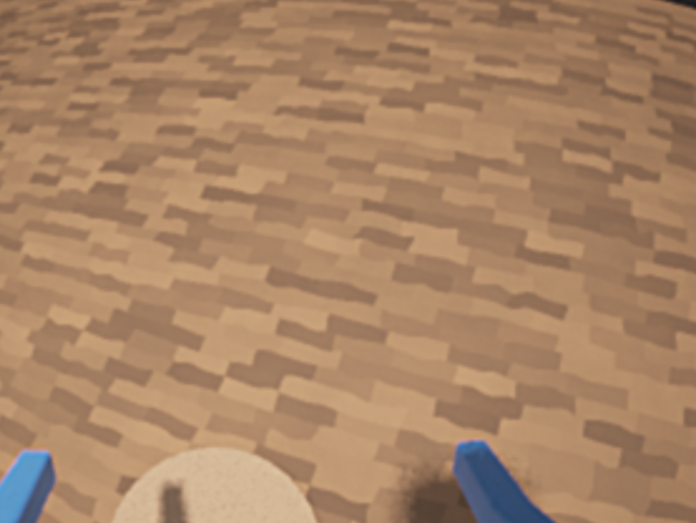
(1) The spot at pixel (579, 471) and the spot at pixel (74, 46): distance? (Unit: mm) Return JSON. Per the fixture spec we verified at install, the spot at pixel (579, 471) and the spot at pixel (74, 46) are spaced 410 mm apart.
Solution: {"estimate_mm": 410}
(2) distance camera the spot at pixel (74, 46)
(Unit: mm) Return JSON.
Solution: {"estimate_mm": 374}
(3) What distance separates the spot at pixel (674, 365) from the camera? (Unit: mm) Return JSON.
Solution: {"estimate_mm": 209}
